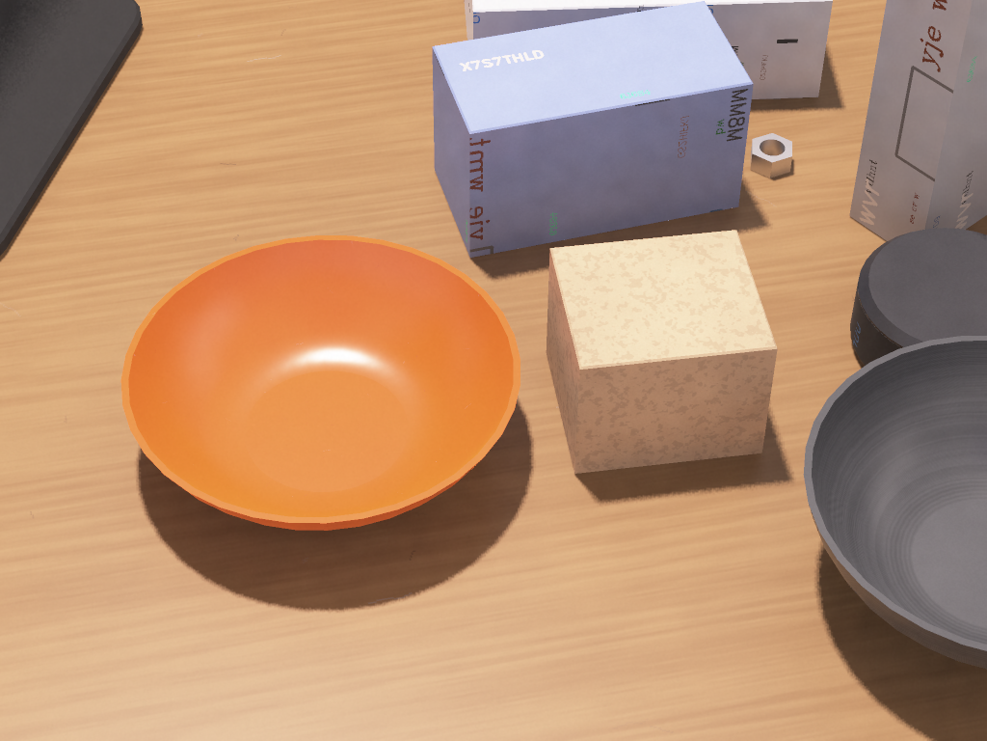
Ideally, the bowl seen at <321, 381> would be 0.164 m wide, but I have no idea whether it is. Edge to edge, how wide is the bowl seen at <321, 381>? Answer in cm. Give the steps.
Depth ≈ 85.6 cm
Opposite edges: (121, 383), (520, 383)
Size in the image = 520 − 121 = 399 px
Focal length ≈ 2090 px
Physical size = depth × size in the image ÷ focal length = 85.6 × 399 ÷ 2090 = 16.3 cm
